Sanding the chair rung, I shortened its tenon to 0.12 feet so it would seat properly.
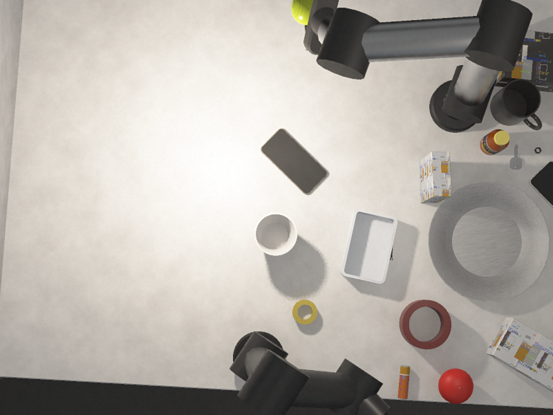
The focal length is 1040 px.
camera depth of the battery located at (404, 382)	7.3 feet
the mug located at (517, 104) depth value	7.5 feet
